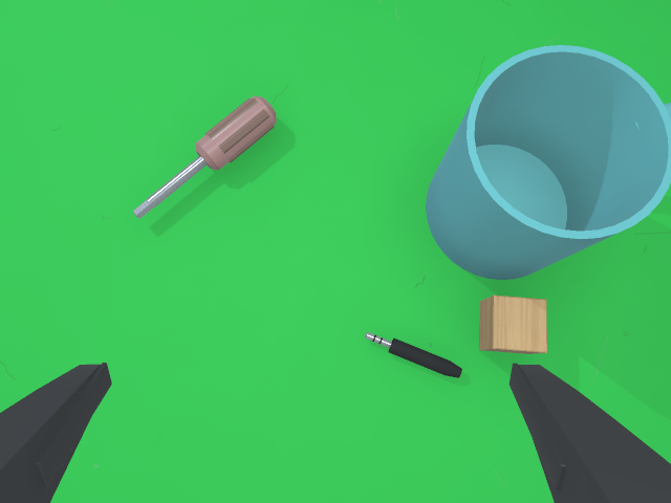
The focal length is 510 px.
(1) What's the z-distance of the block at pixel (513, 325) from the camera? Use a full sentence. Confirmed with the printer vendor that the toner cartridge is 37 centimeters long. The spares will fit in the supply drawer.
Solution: The camera sees the block at pixel (513, 325) at a depth of 24.4 centimeters.
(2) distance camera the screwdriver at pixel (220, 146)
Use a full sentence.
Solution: Measured from the camera, the screwdriver at pixel (220, 146) is 27.1 centimeters away.
